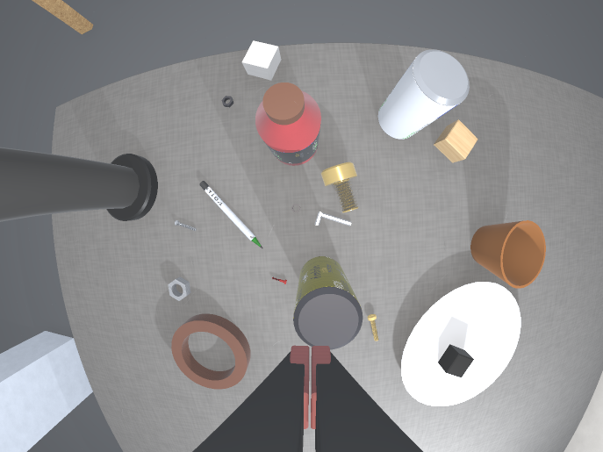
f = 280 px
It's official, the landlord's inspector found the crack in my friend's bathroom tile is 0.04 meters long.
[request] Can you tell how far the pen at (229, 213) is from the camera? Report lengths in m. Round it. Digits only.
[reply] 0.32
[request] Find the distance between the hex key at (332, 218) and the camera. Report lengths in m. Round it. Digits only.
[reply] 0.32
